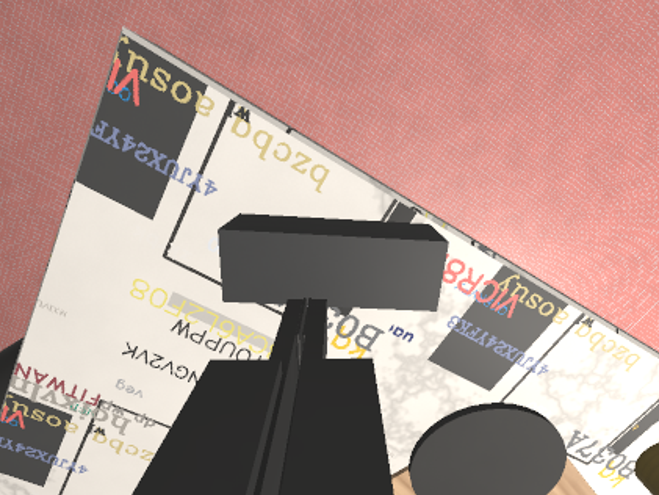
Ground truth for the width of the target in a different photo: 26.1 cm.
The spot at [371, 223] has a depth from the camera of 12.8 cm.
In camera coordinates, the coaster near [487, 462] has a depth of 16.6 cm.
